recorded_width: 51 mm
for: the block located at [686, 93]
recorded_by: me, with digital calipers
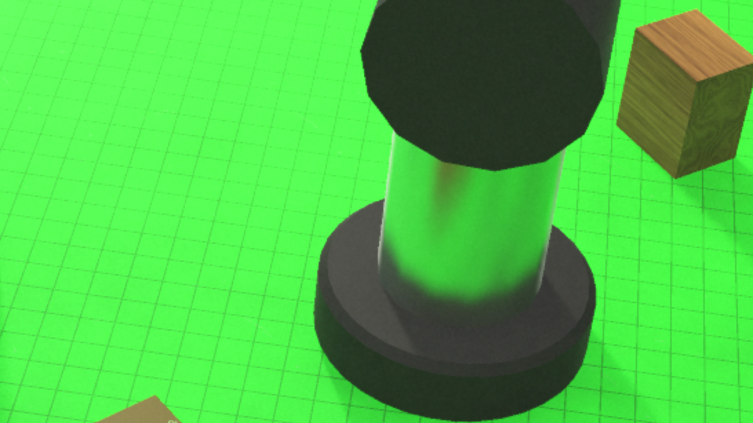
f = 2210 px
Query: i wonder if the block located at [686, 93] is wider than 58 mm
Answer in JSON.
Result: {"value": false}
